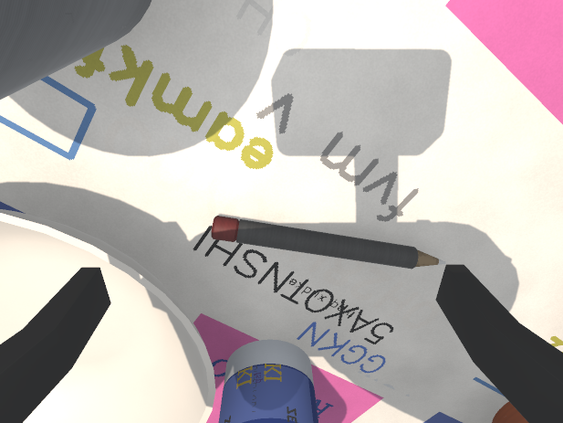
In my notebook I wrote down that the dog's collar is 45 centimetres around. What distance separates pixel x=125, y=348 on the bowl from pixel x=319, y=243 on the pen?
11.9 centimetres.

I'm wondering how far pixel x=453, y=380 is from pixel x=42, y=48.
24.4 centimetres.

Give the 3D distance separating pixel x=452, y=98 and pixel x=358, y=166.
4.2 centimetres.

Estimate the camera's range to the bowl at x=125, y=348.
17.6 centimetres.

